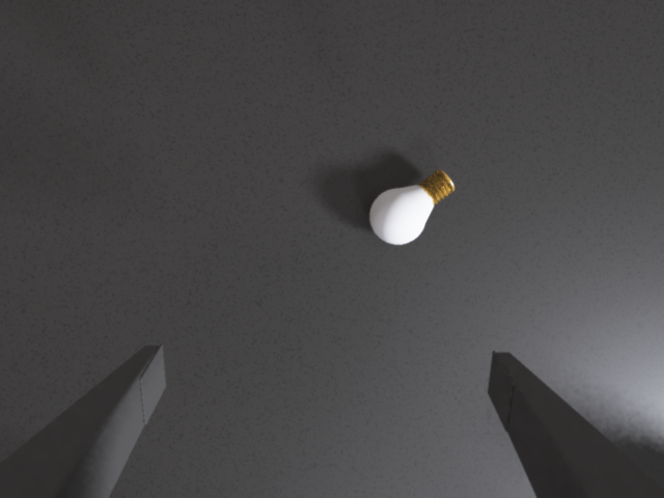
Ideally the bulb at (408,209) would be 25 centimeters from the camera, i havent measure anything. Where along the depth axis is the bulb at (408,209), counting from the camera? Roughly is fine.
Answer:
About 26 centimeters
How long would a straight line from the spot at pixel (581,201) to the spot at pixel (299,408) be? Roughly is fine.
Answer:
About 19 centimeters
